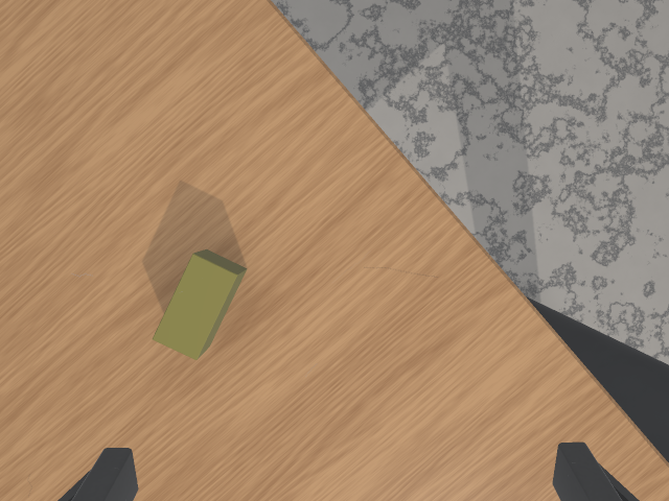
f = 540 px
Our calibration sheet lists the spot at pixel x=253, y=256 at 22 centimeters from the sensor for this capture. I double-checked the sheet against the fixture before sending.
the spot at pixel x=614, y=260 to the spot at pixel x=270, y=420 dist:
60.1 centimeters
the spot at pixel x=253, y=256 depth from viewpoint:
22 centimeters
